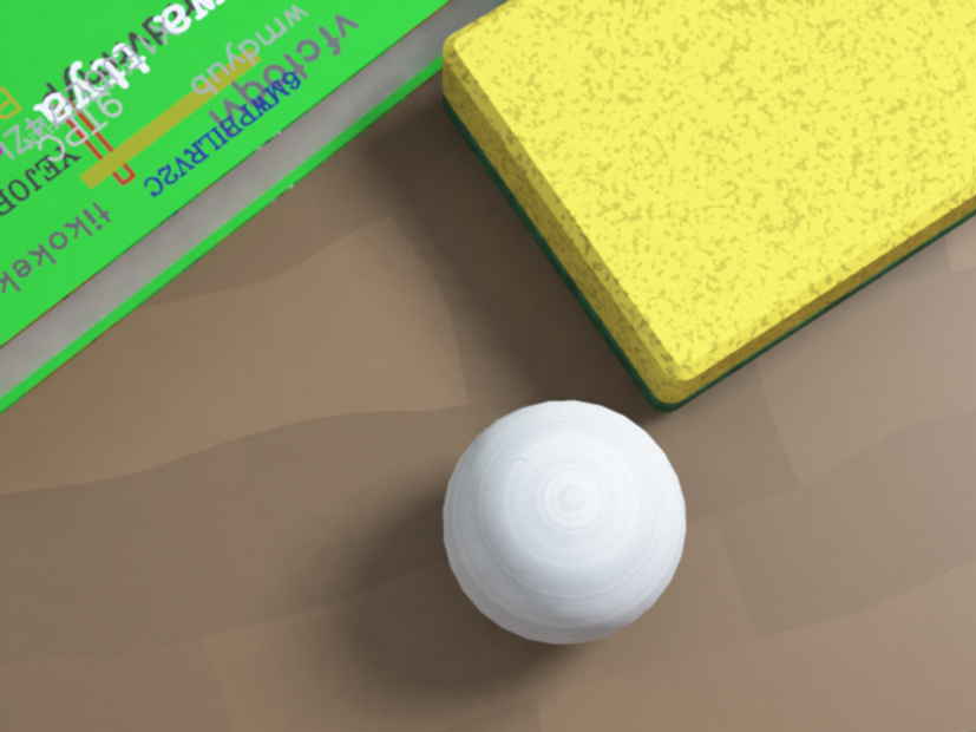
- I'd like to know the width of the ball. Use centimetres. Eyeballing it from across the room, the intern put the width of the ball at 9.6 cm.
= 3.8
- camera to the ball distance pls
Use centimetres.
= 27.1
